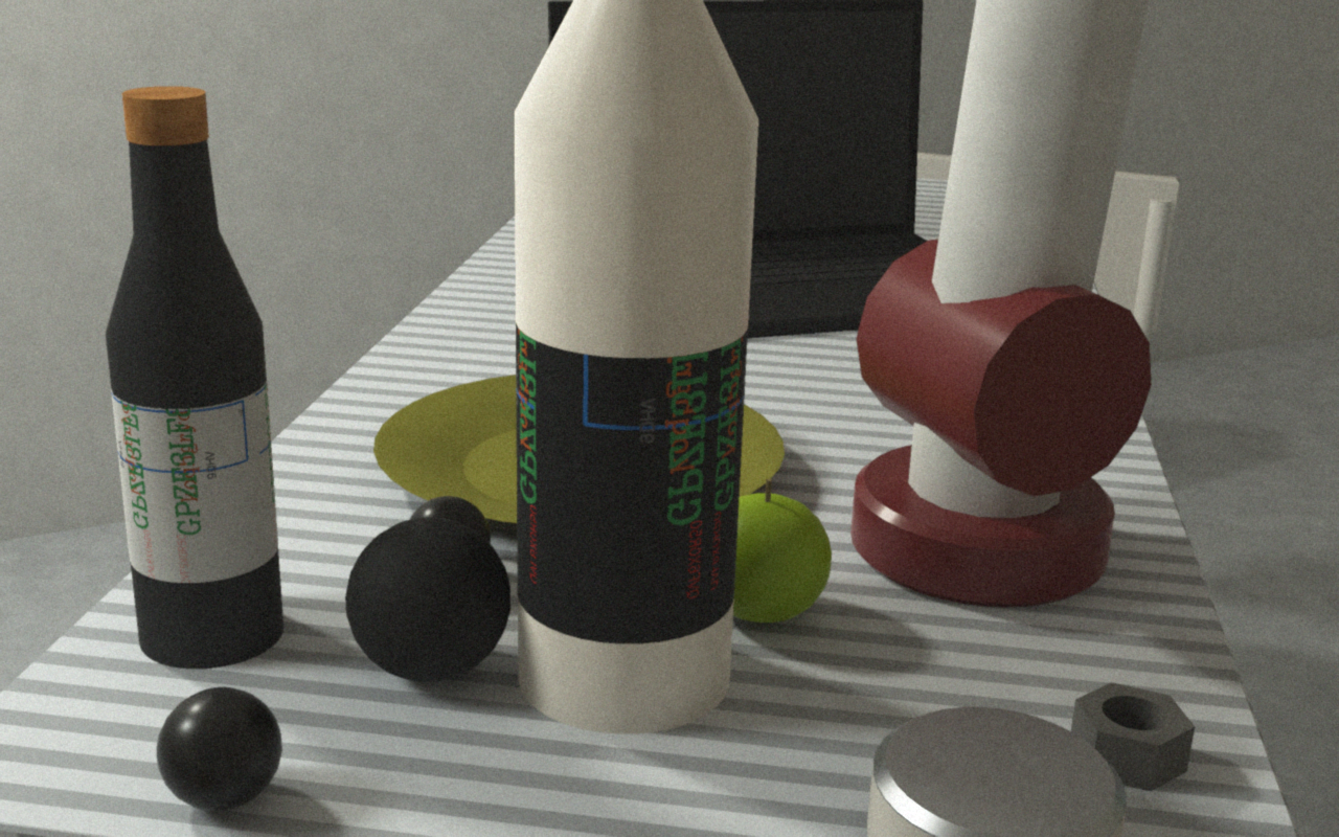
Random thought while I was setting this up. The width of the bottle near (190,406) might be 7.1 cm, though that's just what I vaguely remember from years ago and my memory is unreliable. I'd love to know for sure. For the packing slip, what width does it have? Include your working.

Distance ~ 60.0 cm
Opposite edges: (111, 382), (265, 371)
Span in pixels = sqrt((265 - 111)**2 + (382 - 371)**2) = 154 px
Focal length ~ 1520 px
Real span = distance * span in pixels / focal length = 60.0 * 154 / 1520 = 6.1 cm
